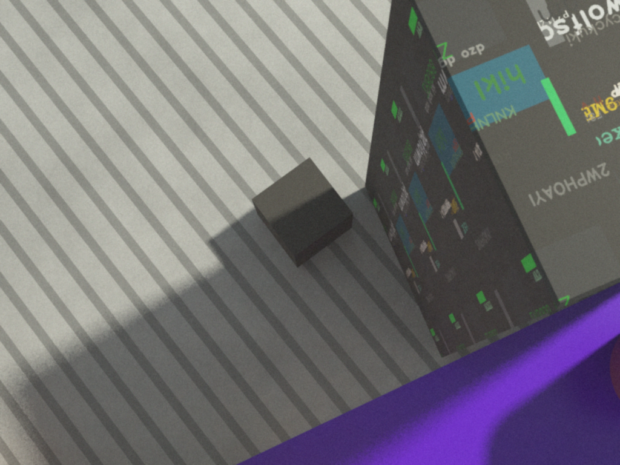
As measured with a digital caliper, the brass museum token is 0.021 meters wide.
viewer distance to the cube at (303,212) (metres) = 0.31
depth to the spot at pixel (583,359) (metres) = 0.323
